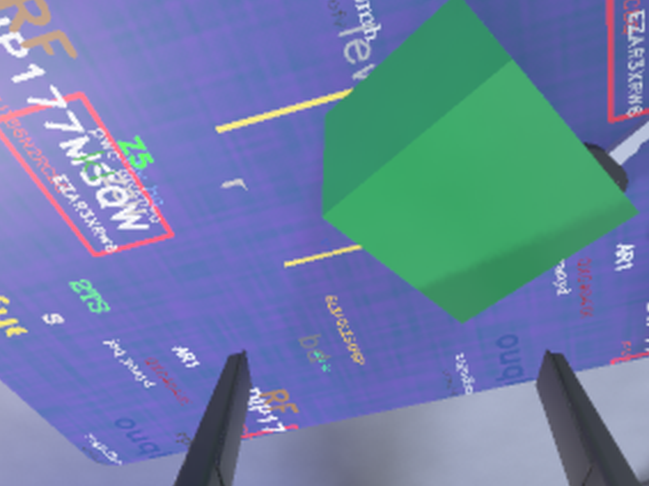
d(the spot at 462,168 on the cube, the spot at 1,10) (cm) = 11.5
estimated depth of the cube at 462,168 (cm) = 9.5
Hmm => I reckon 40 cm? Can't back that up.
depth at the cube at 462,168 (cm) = 9.5
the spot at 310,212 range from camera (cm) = 16
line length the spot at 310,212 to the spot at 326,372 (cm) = 8
